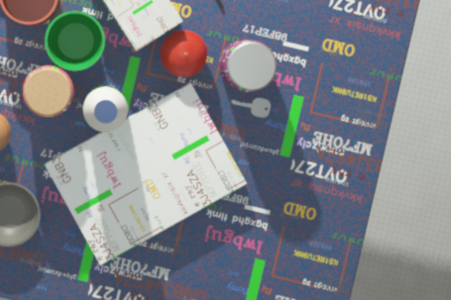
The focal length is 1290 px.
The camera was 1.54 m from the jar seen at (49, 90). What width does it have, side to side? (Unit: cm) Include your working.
Distance from the camera = 154.0 cm, as given
Opposite edges: (23, 91), (73, 91)
Size in pixels = 73 - 23 = 50 px
Physical size = distance from the camera · size in pixels / focal length = 154.0 · 50 / 1290 = 6.0 cm
